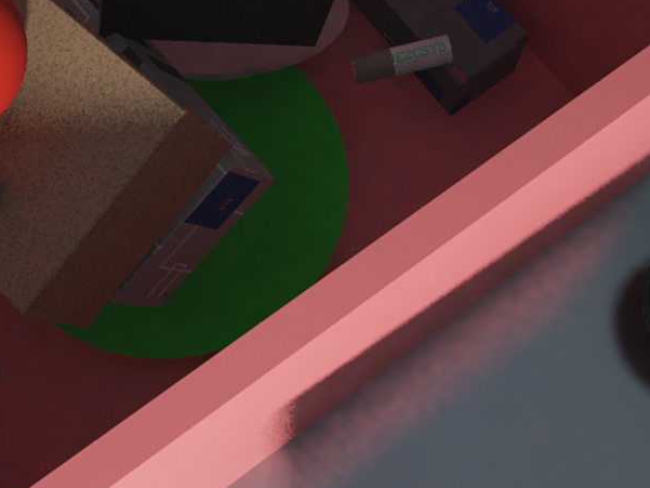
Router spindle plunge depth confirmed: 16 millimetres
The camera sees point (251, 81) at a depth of 538 millimetres.
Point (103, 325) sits 491 millimetres from the camera.
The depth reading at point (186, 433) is 282 millimetres.
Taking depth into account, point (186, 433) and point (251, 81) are 292 millimetres apart.
